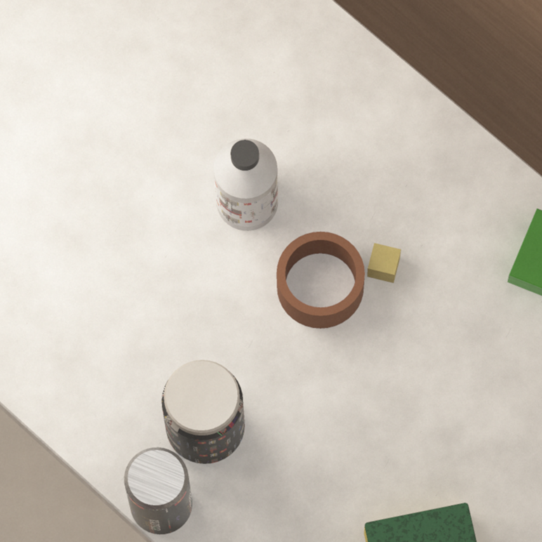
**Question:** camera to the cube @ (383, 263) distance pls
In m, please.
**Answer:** roughly 3.22 metres

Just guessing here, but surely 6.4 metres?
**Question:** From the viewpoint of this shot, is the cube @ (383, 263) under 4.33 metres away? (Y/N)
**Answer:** Y

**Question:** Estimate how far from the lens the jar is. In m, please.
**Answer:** roughly 3.07 metres

